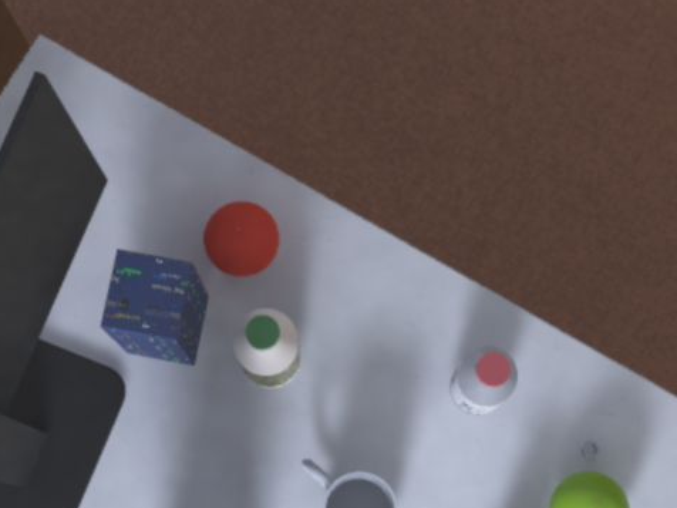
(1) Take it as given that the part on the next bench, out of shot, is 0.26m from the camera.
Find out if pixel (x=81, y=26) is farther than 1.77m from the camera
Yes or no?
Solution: Yes
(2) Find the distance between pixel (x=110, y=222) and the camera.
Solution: 1.55m
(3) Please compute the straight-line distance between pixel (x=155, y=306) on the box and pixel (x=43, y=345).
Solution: 0.22m
